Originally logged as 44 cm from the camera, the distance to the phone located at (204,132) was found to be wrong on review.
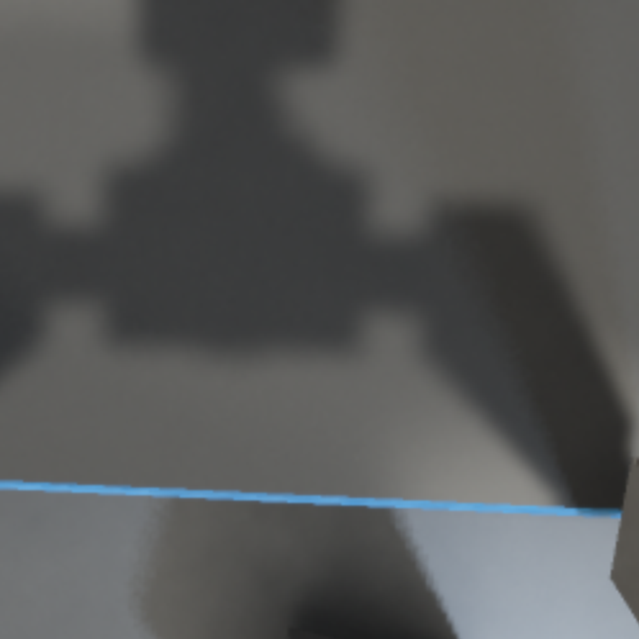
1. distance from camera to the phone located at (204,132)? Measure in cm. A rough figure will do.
9 cm
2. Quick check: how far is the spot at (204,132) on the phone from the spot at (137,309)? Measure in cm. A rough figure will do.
2 cm
